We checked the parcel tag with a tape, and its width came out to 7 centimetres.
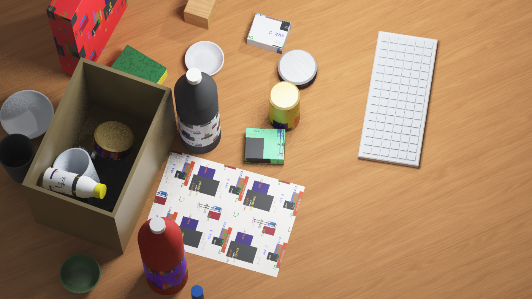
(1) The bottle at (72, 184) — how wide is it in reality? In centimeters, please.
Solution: 4 centimetres
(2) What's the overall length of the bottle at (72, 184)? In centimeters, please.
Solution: 13 centimetres
